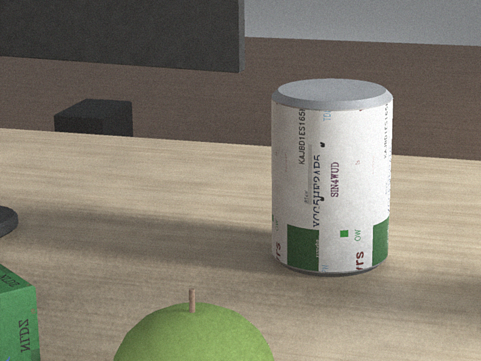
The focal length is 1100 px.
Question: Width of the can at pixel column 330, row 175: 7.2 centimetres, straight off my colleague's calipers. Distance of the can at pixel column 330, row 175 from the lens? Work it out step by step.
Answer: Actual size ≈ 7.2 cm (given)
Edges: (272, 178), (389, 178)
Apparent size = 389 - 272 = 117 px
Distance = focal length * actual size / apparent size = 1100 * 7.2 / 117 = 67.7 cm
